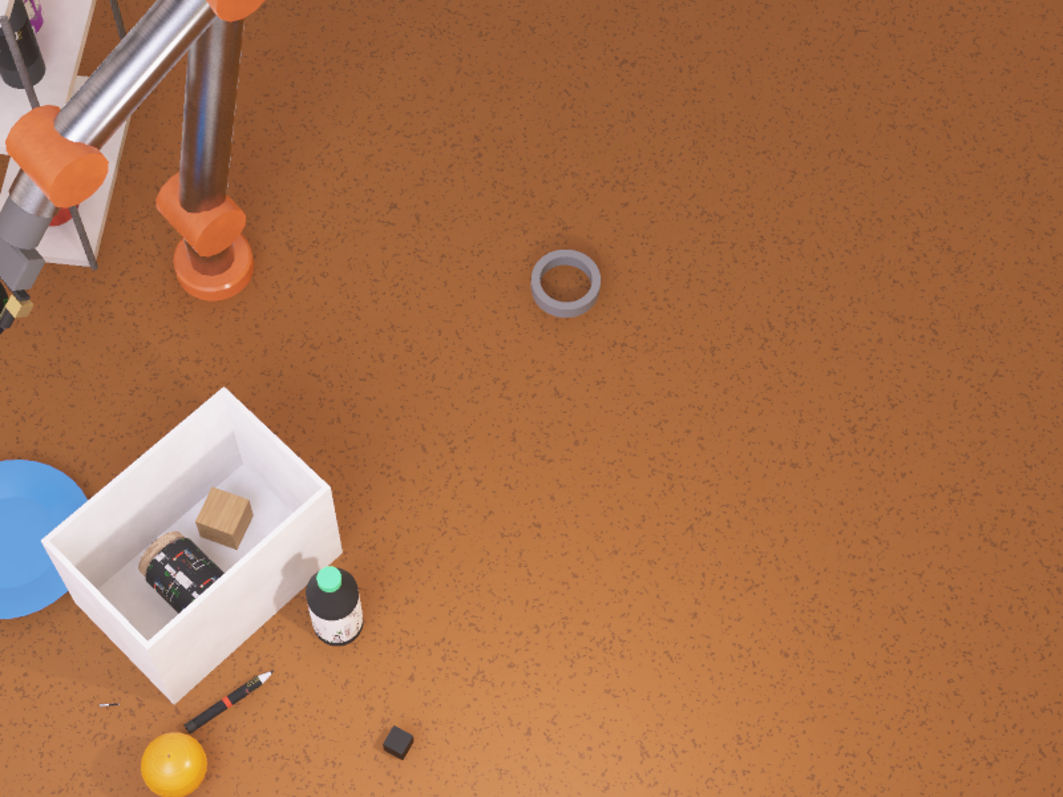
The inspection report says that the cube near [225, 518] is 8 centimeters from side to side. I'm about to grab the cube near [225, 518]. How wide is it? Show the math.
Real size ≈ 8.0 cm (your figure)
There's nothing to calculate: the width is 8.0 cm.
